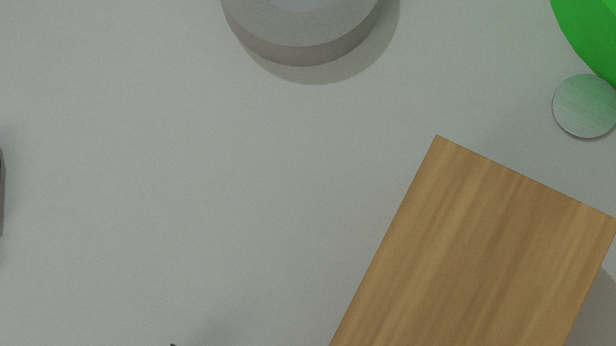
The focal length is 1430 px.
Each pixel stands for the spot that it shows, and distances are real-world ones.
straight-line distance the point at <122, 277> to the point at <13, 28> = 97 millimetres.
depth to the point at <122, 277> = 467 millimetres.
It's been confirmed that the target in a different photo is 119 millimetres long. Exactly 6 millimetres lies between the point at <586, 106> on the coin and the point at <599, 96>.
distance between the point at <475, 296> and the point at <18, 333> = 155 millimetres.
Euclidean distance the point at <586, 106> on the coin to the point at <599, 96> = 6 millimetres.
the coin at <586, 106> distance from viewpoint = 484 millimetres.
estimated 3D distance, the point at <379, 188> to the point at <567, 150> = 65 millimetres.
